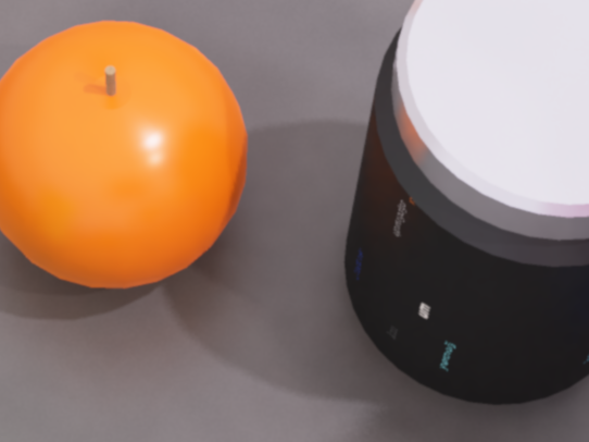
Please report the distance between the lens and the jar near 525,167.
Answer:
~40.2 cm
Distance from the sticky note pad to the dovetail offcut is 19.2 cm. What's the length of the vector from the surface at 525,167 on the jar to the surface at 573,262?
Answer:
~2.7 cm
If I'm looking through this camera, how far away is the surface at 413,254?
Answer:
~43.8 cm
